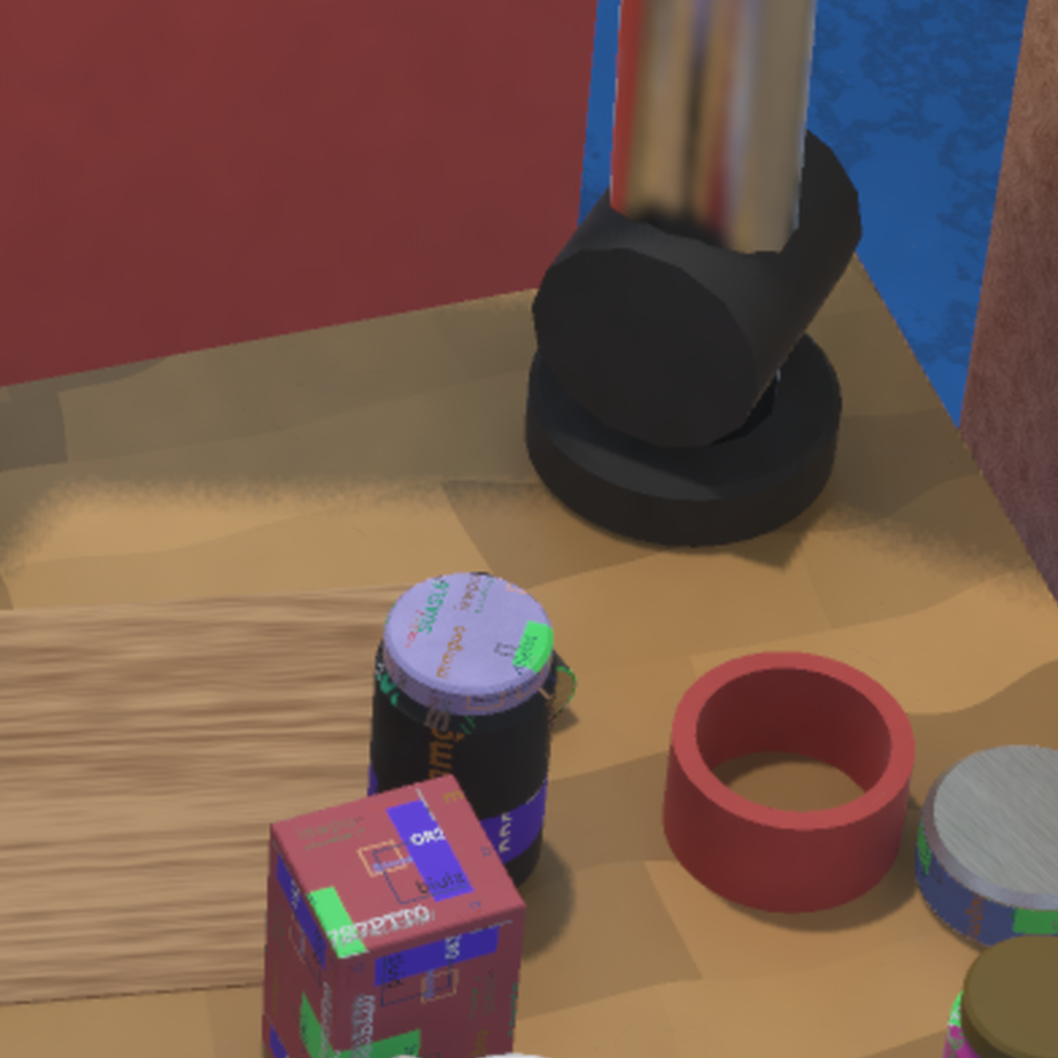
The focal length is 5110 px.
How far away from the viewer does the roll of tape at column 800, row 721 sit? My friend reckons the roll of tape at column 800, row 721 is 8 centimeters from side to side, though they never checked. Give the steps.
True size ≈ 9.2 cm
Edge pixels: (667, 767), (905, 797)
Size in the image = sqrt((905 - 667)^2 + (797 - 767)^2) = 240 px
Depth = focal length * true size / size in the image = 5110 * 9.2 / 240 = 195.9 cm
